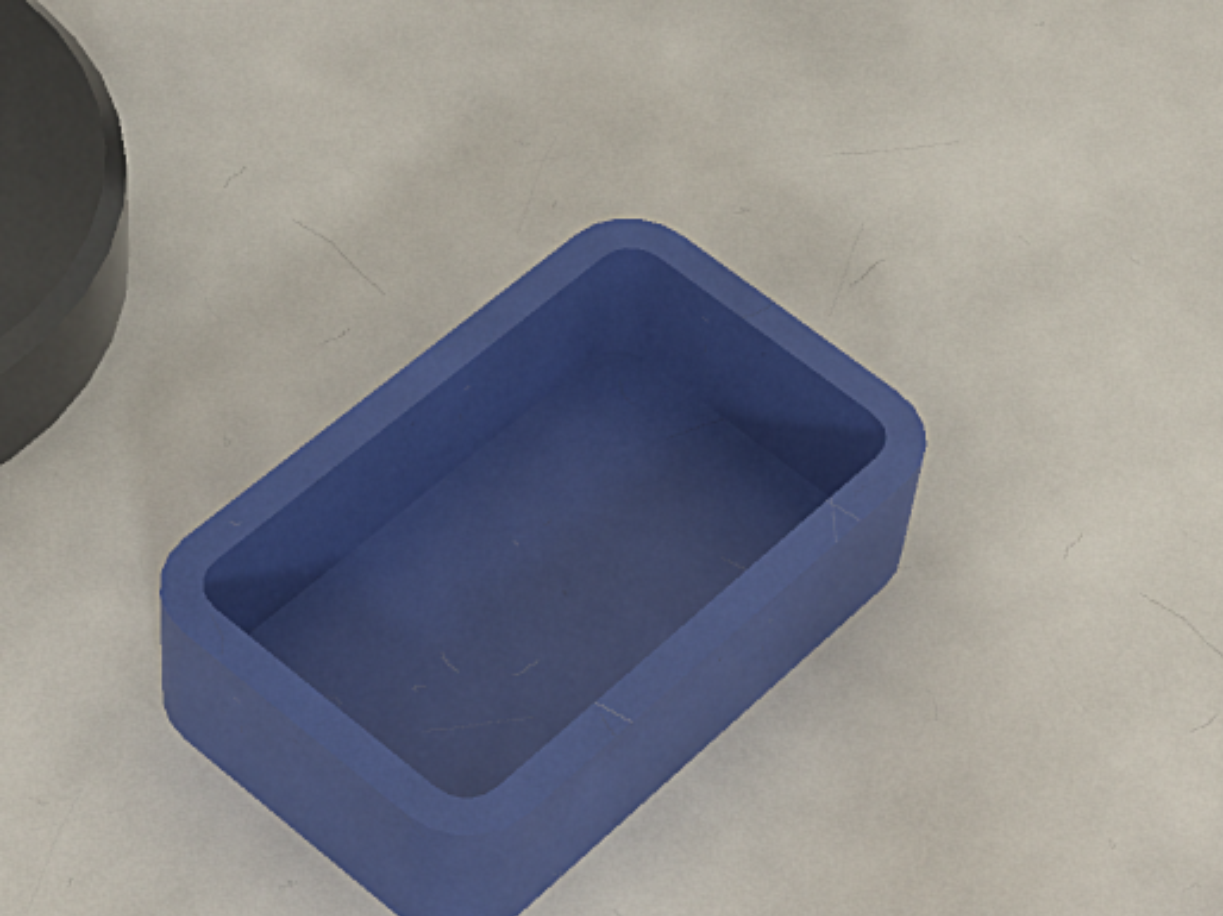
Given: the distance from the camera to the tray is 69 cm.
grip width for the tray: 8.4 cm
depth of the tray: 69 cm
